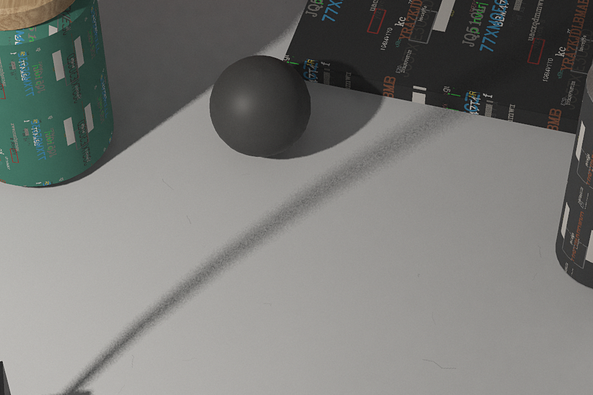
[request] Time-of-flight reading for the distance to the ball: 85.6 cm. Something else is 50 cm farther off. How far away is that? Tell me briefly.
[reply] That comes to 135.6 cm.
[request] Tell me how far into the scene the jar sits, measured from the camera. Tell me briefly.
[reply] The camera is 80.8 cm from the jar.
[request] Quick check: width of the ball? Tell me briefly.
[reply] 5.5 cm
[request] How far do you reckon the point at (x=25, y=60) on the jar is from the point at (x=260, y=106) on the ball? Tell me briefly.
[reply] 13.1 cm
